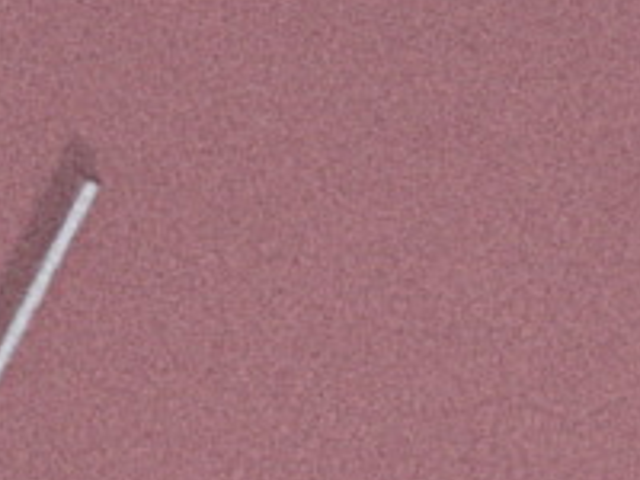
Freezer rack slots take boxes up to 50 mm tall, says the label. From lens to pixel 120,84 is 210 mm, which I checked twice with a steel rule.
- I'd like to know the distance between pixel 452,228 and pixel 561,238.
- 18 mm
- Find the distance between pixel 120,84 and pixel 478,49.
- 54 mm
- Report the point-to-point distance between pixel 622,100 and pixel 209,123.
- 63 mm
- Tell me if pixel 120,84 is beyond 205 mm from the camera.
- Yes
